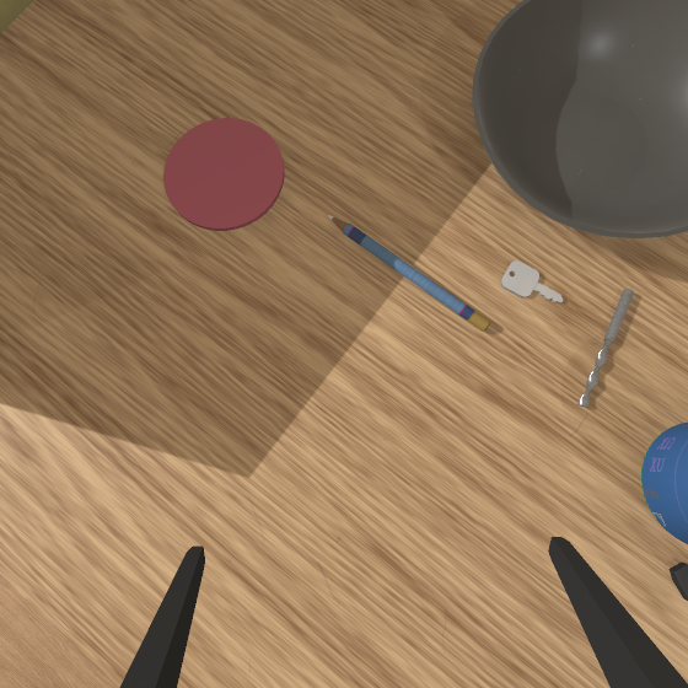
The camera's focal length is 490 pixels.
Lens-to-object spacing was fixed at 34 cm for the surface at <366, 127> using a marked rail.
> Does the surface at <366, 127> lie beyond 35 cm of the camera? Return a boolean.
false
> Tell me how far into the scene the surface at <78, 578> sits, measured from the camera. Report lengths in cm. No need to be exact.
29 cm
